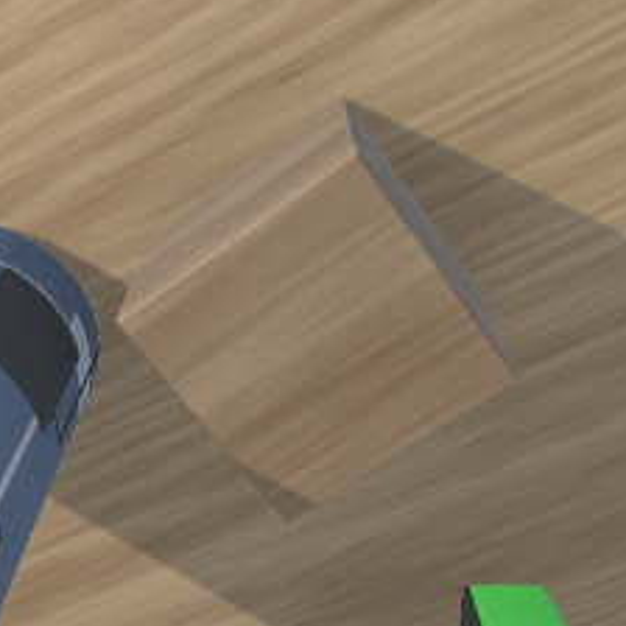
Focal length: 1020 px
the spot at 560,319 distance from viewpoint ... 272 mm
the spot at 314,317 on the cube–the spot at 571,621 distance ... 158 mm
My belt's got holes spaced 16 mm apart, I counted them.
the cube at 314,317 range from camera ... 206 mm
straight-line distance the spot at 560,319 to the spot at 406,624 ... 105 mm
